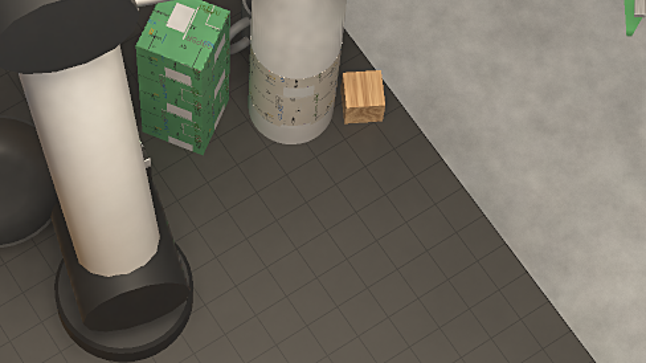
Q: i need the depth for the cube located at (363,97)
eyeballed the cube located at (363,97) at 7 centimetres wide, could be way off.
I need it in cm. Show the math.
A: Actual span ~ 4.1 cm
Edges: (342, 98), (383, 95)
Span in pixels = sqrt((383 - 342)**2 + (98 - 95)**2) = 41 px
Focal length ~ 2060 px
Distance = focal length * actual span / span in pixels = 2060 * 4.1 / 41 = 206.0 cm
